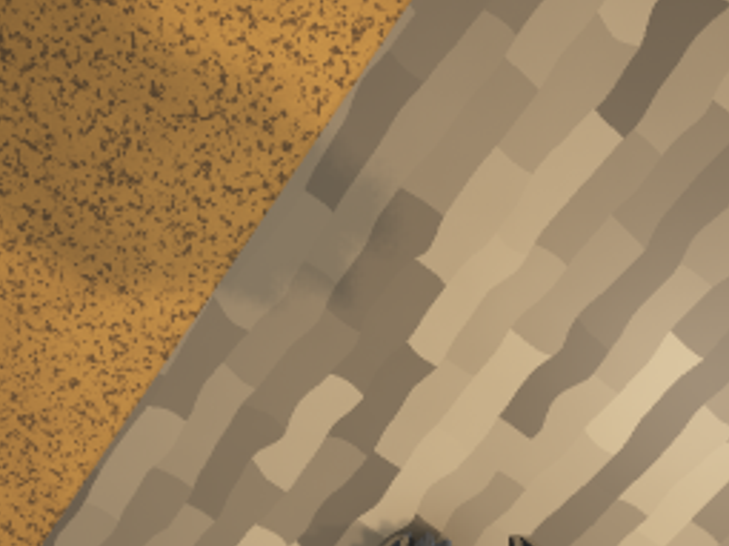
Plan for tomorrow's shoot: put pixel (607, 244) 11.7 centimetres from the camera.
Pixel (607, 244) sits 19.4 centimetres from the camera.
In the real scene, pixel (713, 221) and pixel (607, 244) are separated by 3.7 centimetres, point to point.
